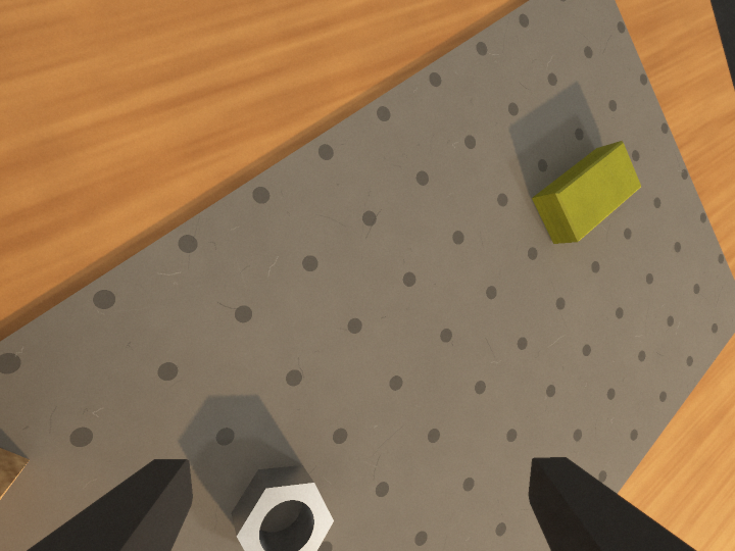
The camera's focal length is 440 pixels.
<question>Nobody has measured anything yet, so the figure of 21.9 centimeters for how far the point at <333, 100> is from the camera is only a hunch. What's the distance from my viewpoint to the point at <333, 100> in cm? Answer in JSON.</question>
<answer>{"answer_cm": 19.1}</answer>
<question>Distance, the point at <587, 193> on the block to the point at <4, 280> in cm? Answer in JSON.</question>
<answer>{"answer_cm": 25.1}</answer>
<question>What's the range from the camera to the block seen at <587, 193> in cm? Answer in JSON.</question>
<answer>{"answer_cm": 22.5}</answer>
